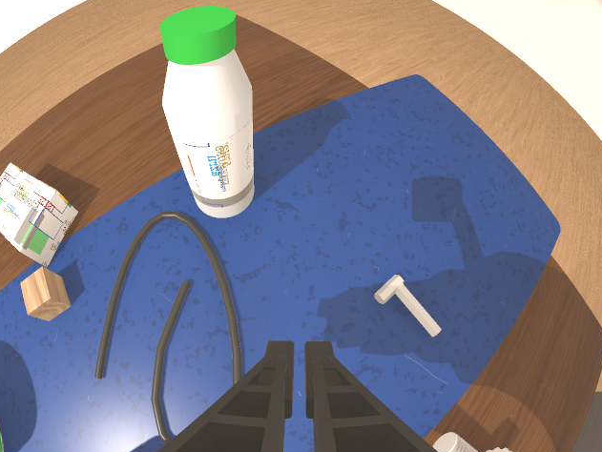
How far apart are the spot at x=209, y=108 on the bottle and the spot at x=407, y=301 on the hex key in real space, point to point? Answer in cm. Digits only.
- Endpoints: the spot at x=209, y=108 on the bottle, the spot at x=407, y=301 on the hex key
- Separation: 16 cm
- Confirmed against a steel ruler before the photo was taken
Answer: 16
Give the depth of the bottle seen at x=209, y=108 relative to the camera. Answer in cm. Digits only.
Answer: 11
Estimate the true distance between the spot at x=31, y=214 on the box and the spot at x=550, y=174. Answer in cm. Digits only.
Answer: 259
